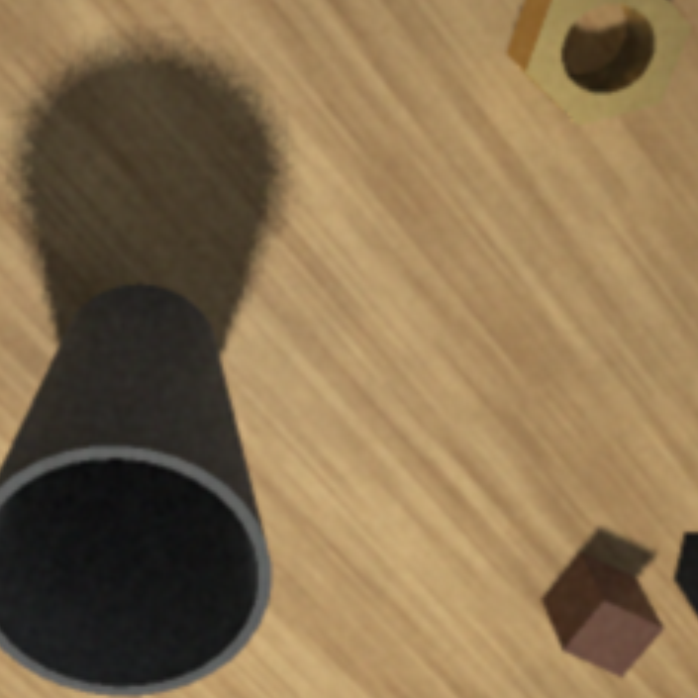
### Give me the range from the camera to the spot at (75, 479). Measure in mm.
317 millimetres

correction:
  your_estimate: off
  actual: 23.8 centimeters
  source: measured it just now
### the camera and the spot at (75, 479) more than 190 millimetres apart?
yes

